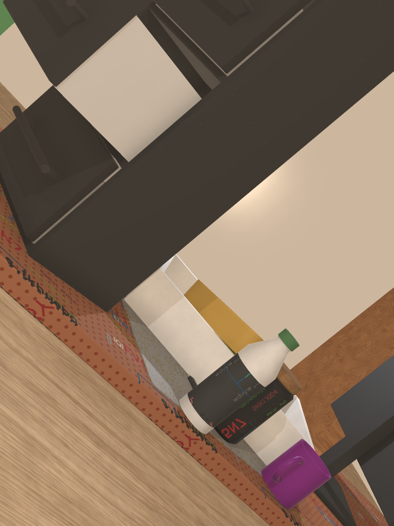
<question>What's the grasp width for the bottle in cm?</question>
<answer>5.7</answer>
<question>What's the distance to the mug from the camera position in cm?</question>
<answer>106.5</answer>
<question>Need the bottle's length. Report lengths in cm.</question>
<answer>17.9</answer>
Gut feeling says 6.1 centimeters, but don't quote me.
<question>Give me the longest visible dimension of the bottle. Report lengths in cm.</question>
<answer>17.9</answer>
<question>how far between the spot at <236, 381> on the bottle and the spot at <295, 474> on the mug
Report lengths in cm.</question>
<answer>20.6</answer>
